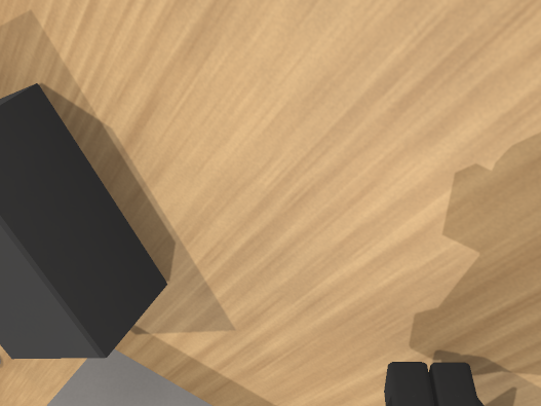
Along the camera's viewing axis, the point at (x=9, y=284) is 145 mm out.
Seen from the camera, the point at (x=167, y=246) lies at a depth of 159 mm.
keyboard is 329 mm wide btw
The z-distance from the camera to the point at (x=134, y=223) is 159 mm.
